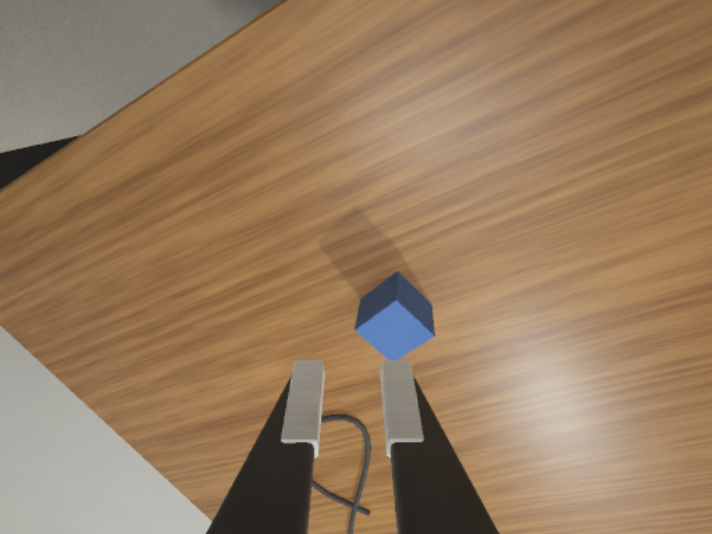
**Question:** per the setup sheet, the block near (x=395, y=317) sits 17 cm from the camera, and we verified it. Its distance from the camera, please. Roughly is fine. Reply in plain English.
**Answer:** No need to estimate: it's 17 cm.

